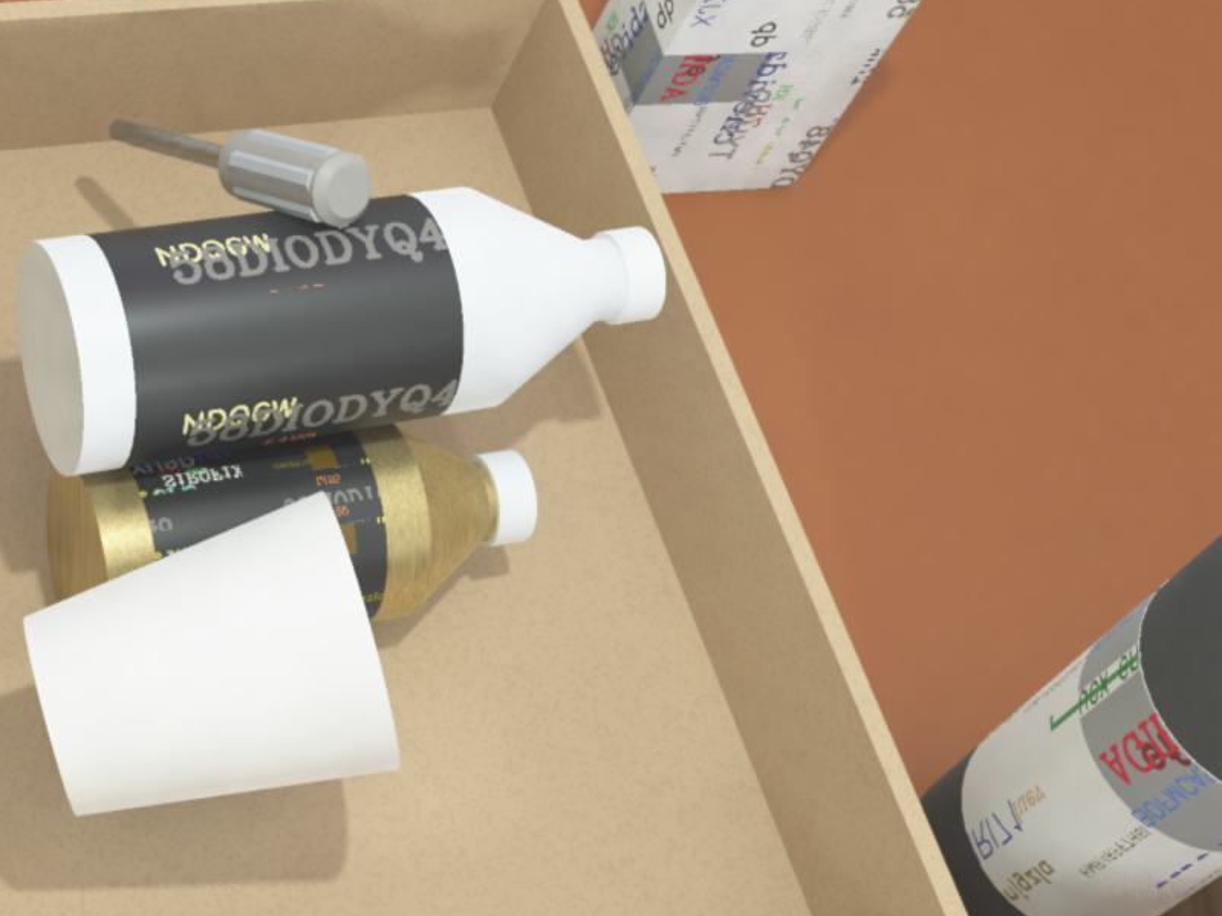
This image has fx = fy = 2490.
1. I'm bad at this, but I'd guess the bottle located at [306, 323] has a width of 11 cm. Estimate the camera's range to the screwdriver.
74 cm.
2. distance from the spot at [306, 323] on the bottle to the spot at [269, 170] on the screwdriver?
5 cm.
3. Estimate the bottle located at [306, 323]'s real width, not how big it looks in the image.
6 cm.
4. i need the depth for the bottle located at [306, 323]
72 cm.
